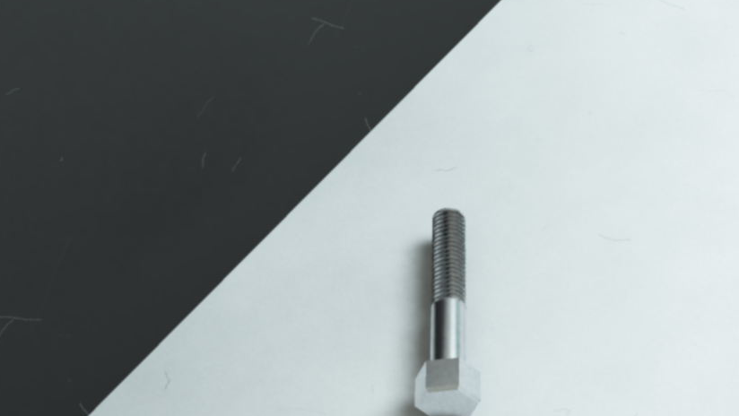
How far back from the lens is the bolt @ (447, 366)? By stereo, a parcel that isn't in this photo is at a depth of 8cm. 38cm
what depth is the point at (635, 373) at 38cm
